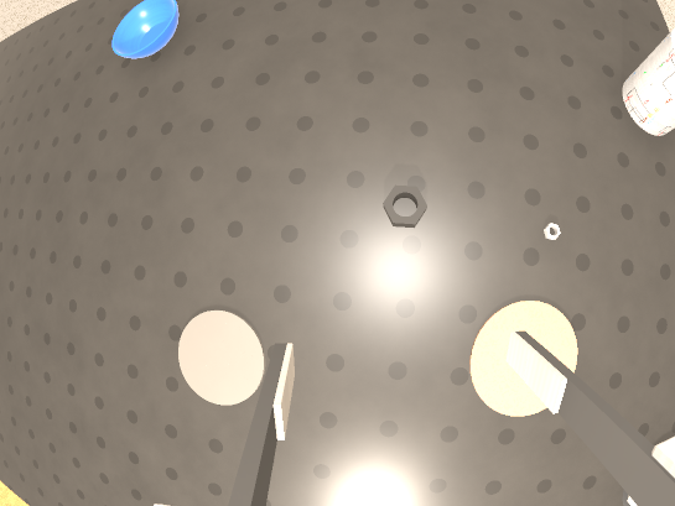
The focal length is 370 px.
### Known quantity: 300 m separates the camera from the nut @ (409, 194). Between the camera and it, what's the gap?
I think there's been a mix-up: it looks like 300 millimeters, not 300 m.

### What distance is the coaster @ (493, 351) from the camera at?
Estimated at 282 millimeters.

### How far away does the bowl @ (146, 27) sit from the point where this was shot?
Roughly 383 millimeters.

